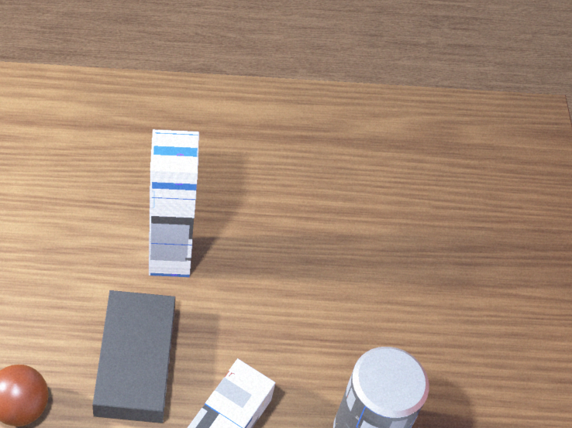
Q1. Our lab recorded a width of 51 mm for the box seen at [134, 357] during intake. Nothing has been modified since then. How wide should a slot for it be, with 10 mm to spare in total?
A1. 61 mm

